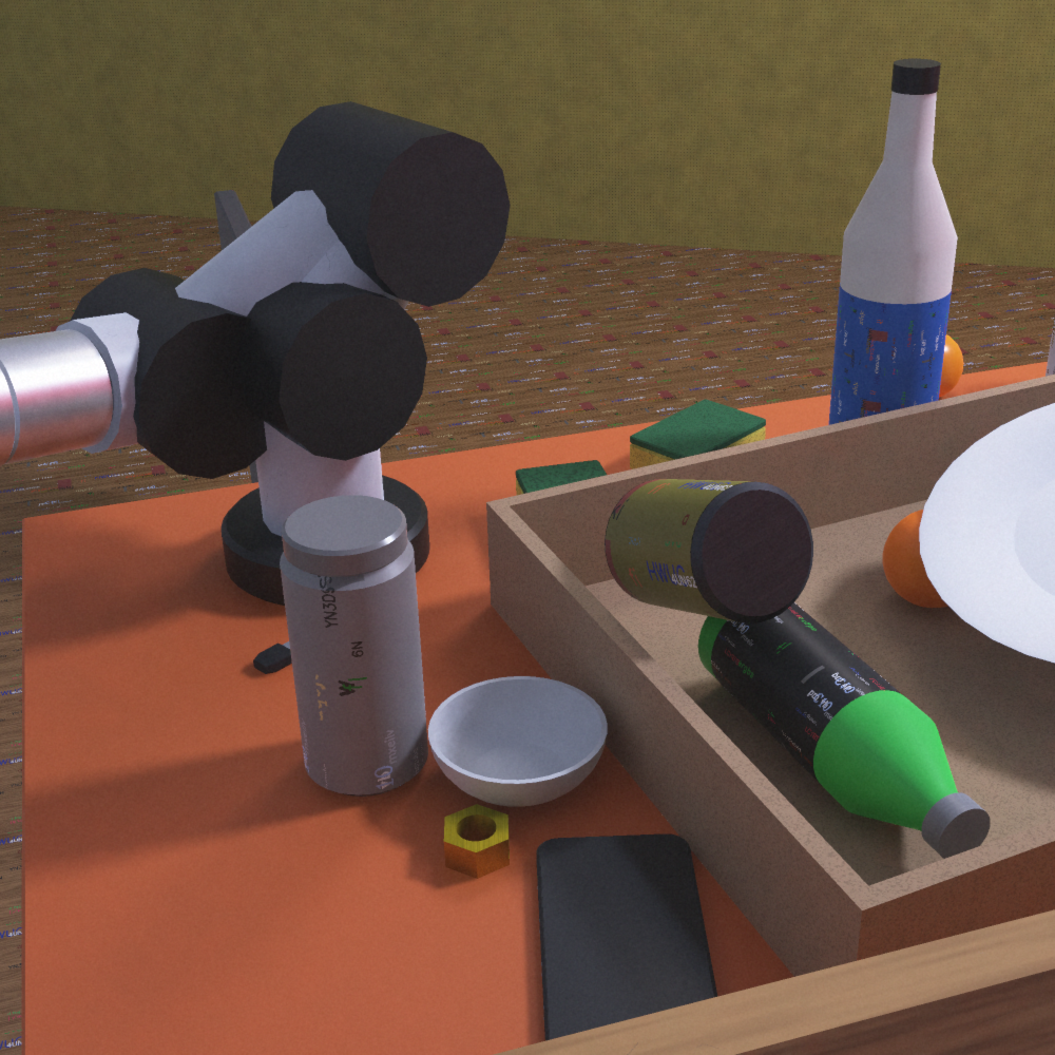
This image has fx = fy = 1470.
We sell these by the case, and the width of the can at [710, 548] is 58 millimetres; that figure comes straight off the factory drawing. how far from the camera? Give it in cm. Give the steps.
True size = 5.8 cm (as stated)
Edges: (706, 615), (711, 480)
Size in pixels = sqrt((711 - 706)^2 + (615 - 480)^2) = 135 px
Depth = focal length * true size / size in pixels = 1470 * 5.8 / 135 = 63.2 cm
